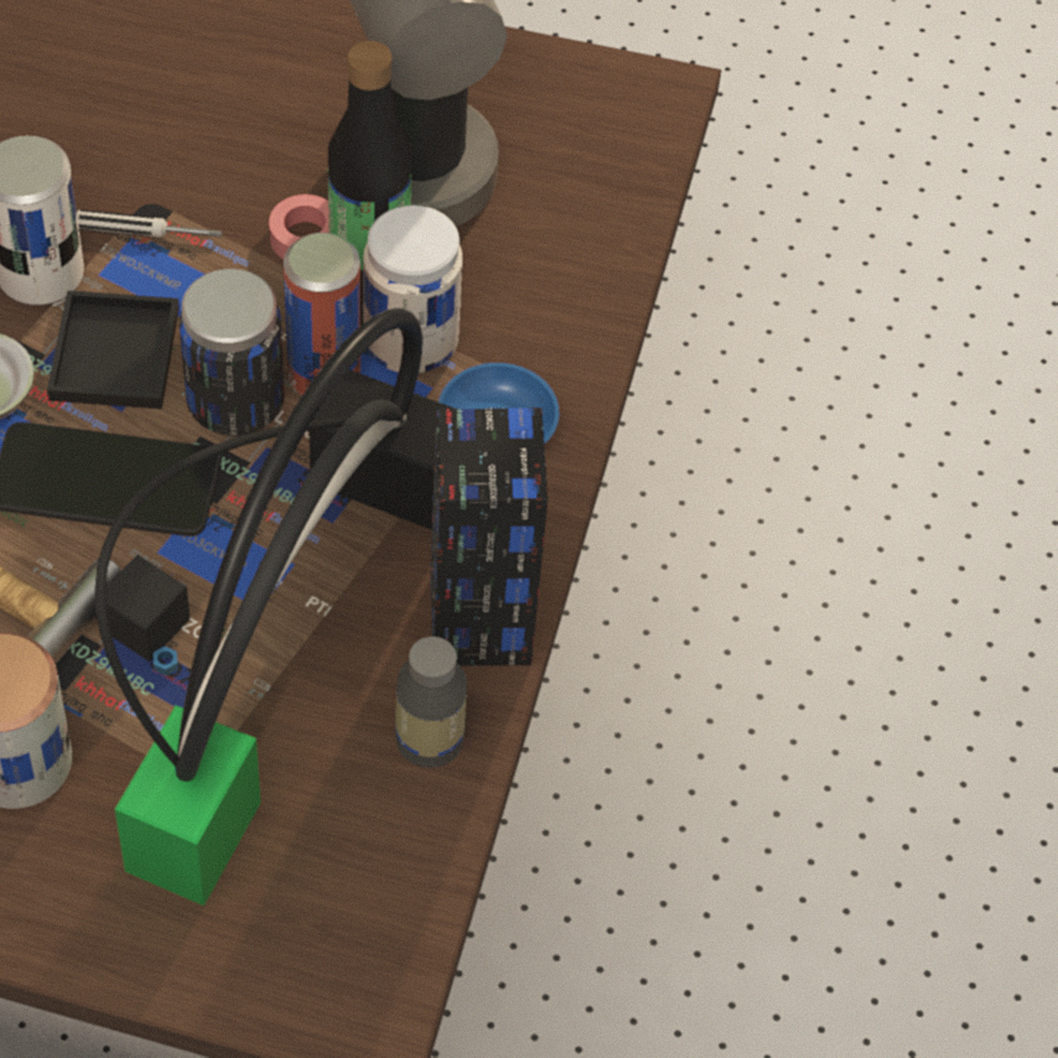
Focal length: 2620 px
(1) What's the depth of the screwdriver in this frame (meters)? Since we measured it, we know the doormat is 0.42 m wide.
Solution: It's about 2 m away.
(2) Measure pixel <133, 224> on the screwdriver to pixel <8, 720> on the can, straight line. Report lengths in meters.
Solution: Around 0.5 m, point to point.
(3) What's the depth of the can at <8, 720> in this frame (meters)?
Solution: The camera is 1.6 m from the can at <8, 720>.
